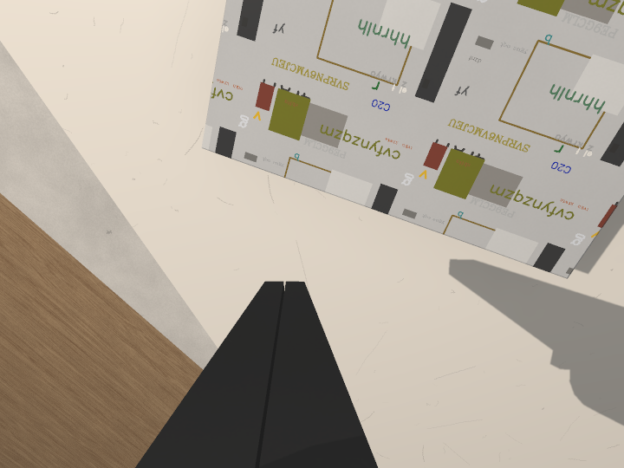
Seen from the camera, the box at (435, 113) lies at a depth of 187 mm.
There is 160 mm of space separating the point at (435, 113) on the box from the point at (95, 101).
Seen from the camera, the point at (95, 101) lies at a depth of 246 mm.
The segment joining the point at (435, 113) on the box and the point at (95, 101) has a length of 160 mm.
